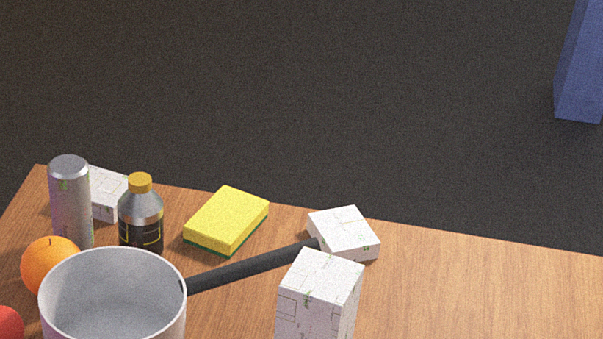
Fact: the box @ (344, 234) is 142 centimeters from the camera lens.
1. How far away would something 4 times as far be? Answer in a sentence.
Going by the figure you gave, it's 568 centimeters.
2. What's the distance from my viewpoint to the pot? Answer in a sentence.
Along the camera's viewing axis, the pot is 132 centimeters out.
